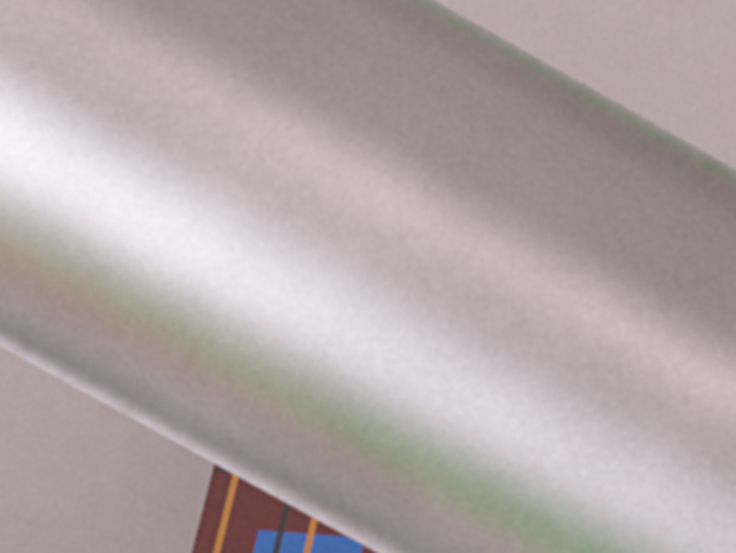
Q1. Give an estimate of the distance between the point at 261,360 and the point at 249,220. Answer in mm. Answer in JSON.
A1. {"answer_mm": 15}

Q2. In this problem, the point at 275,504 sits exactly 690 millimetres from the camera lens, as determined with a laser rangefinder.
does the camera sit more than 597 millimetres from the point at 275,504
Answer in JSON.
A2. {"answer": true}

